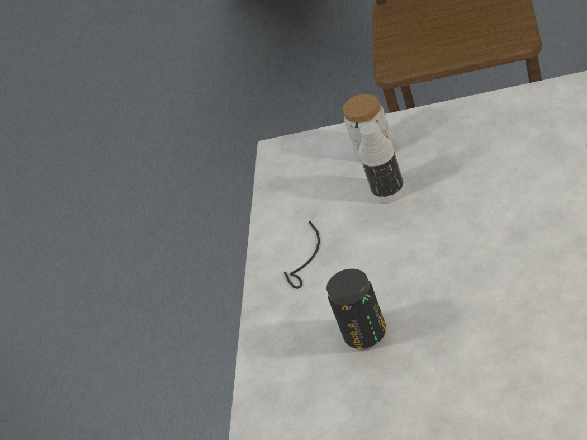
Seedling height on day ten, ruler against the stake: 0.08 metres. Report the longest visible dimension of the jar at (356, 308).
0.12 metres.
